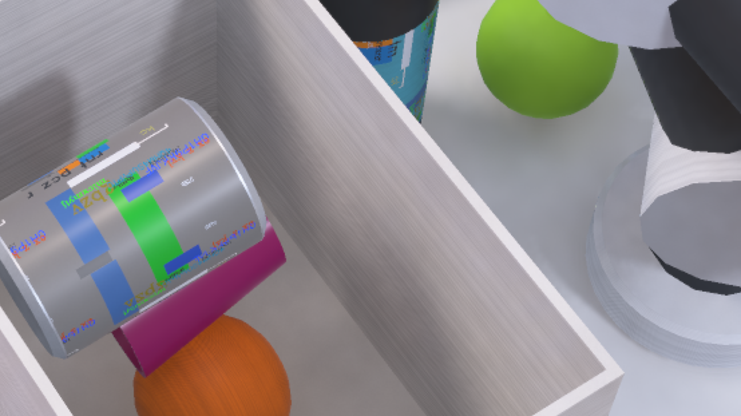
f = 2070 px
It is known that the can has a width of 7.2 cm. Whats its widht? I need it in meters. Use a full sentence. The true width of the can is 0.072 m.
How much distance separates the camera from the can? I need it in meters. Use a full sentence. Along the camera's viewing axis, the can is 0.879 m out.
